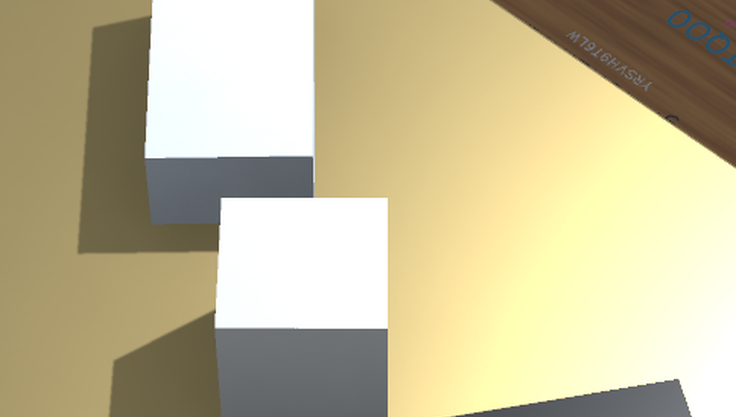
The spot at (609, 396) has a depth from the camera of 60.2 cm.
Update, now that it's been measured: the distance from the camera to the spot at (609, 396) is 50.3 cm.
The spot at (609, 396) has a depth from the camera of 50.3 cm.
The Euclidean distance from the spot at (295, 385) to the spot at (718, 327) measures 8.2 cm.
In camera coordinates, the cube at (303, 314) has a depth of 48.1 cm.
